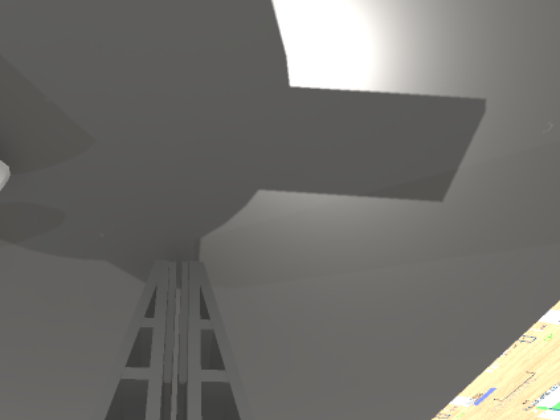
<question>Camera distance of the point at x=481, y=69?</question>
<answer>91 mm</answer>
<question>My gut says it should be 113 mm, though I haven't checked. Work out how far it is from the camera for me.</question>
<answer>91 mm</answer>
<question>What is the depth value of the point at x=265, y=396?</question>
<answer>155 mm</answer>
